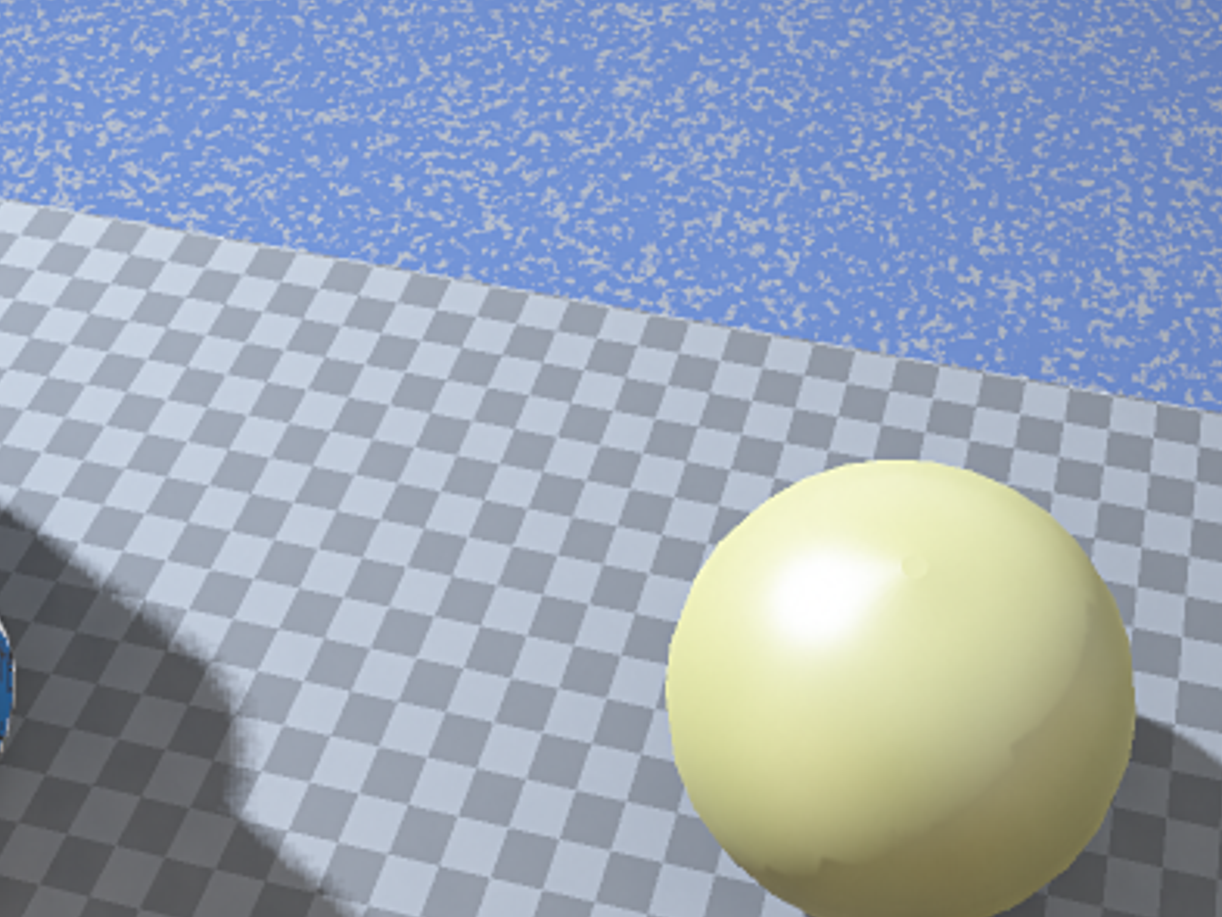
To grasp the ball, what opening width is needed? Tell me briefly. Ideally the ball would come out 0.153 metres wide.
That'd be about 0.062 metres.
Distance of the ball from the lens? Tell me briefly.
It's roughly 0.186 metres from the lens.
